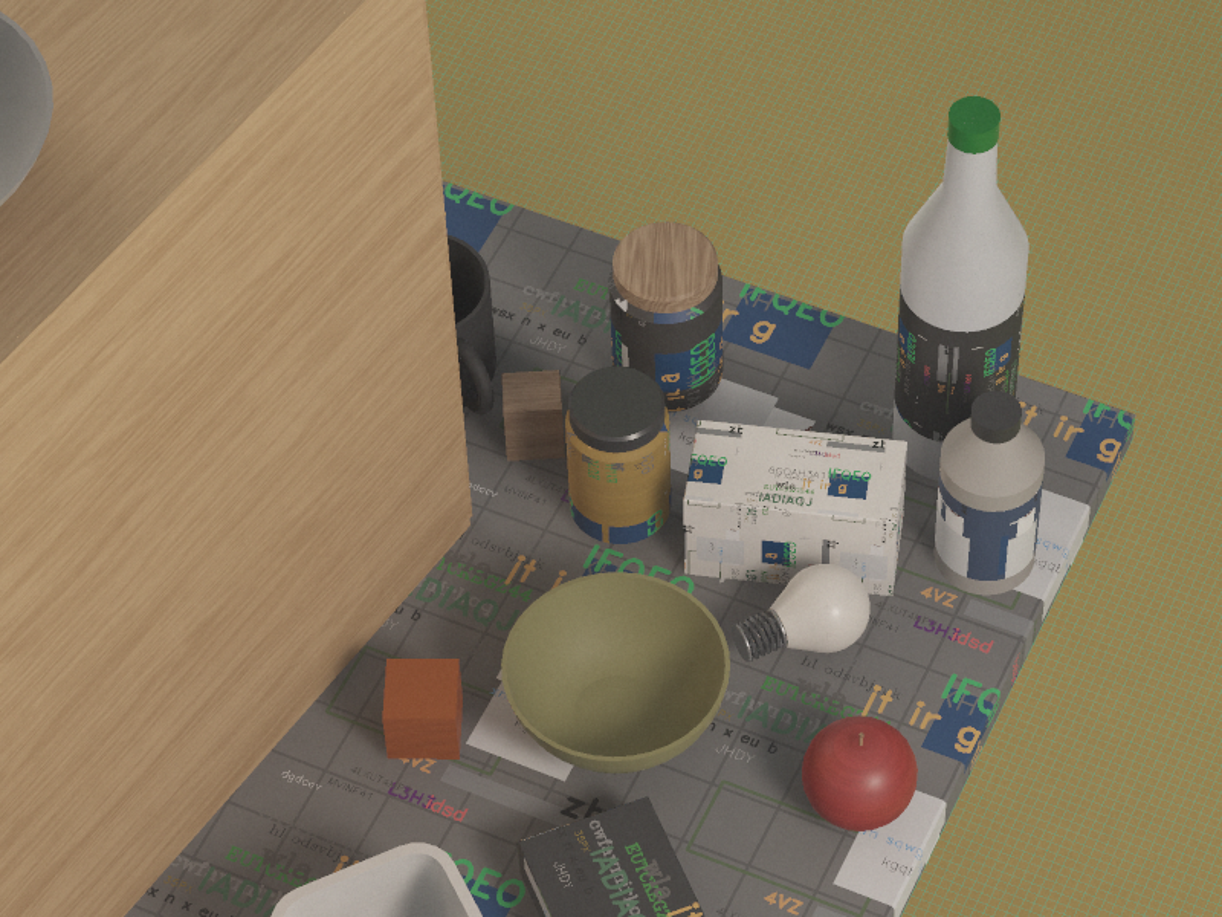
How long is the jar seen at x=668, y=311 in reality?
about 0.4 ft
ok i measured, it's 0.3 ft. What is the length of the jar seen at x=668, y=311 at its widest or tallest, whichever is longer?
0.3 ft
